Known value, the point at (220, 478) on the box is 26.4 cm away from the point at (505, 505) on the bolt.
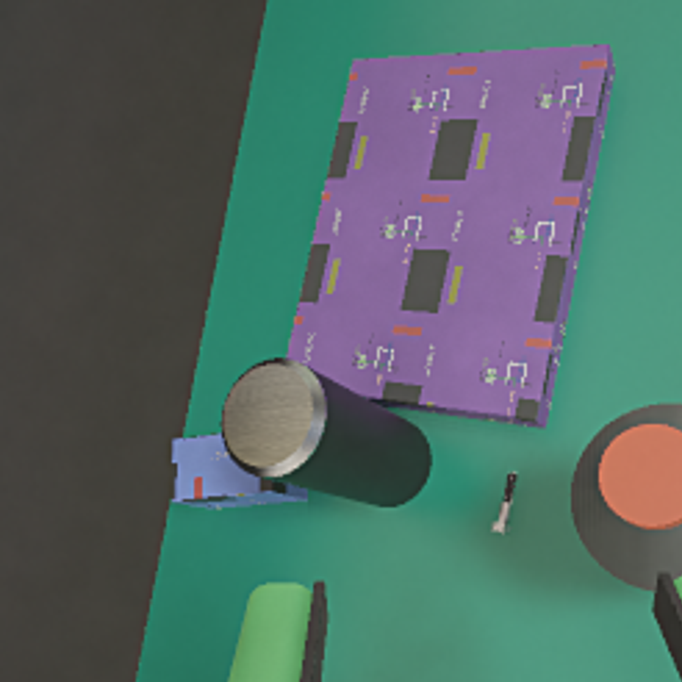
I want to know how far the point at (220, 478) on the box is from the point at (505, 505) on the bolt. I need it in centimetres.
26.4
